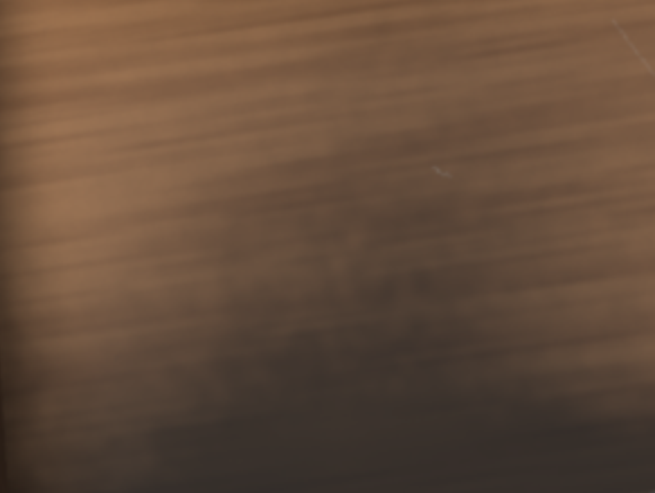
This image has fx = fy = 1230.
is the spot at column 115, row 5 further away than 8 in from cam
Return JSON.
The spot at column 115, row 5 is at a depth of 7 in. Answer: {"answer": false}
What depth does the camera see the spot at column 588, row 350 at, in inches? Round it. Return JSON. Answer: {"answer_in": 6}
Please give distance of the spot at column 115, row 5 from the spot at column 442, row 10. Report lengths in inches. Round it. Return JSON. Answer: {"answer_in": 2}
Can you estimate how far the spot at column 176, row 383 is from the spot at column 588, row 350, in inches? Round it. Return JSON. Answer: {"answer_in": 2}
